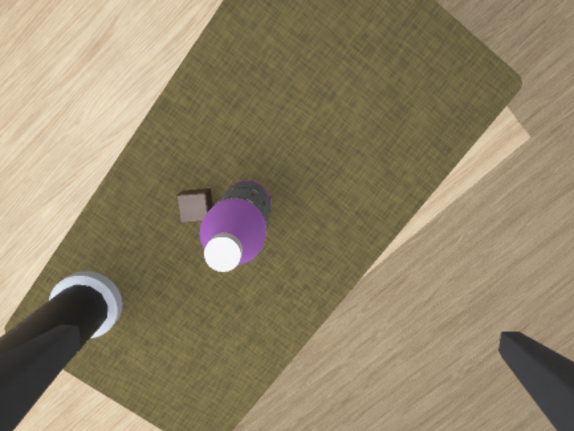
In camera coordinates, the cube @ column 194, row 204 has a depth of 50 centimeters.
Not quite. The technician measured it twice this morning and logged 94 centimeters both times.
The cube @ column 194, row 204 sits 94 centimeters from the camera.
